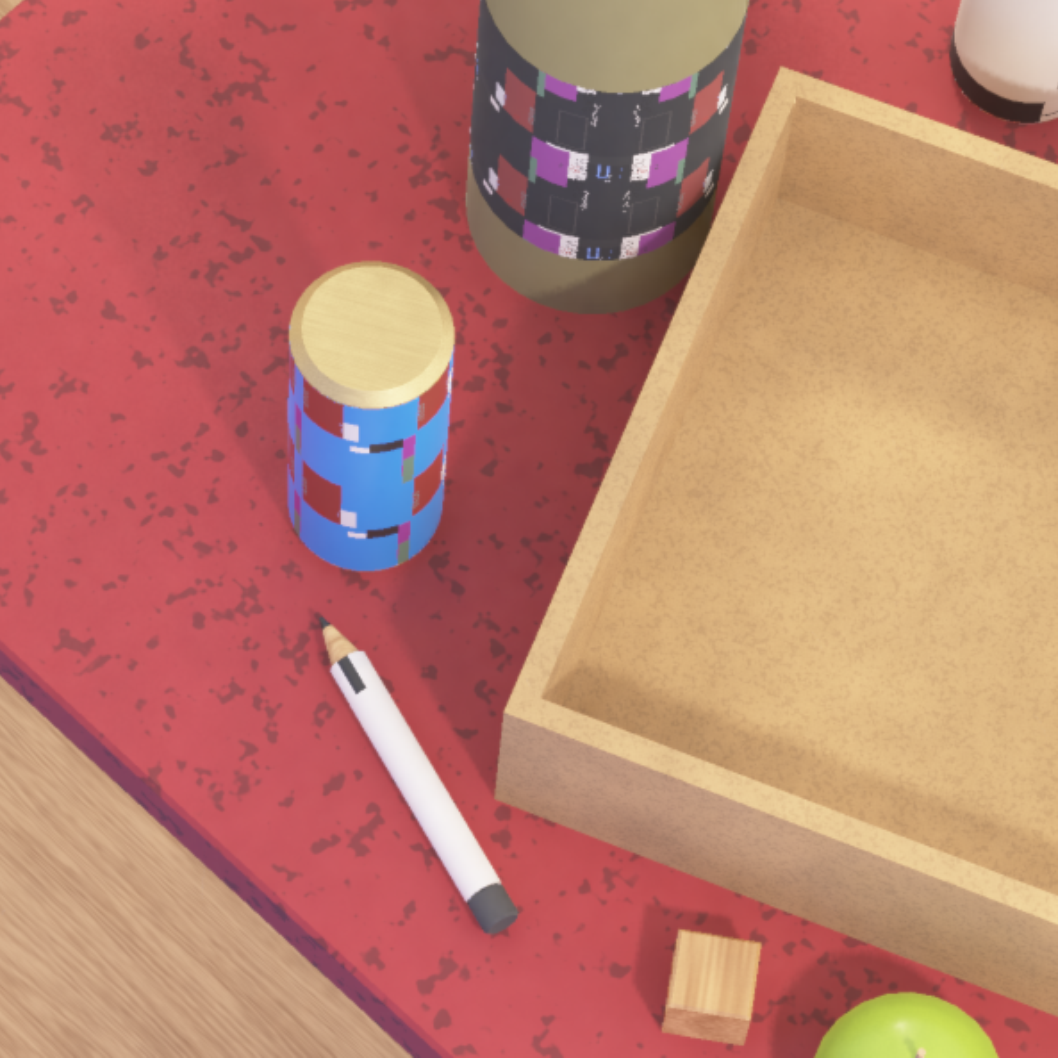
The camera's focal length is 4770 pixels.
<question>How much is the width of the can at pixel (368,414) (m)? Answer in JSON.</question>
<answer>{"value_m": 0.05}</answer>
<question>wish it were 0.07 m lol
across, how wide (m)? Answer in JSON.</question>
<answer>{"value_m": 0.05}</answer>
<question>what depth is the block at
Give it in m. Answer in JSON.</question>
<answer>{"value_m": 1.54}</answer>
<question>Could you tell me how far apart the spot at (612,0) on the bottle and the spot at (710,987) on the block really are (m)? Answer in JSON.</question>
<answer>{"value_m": 0.32}</answer>
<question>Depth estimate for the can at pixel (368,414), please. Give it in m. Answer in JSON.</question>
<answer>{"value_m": 1.52}</answer>
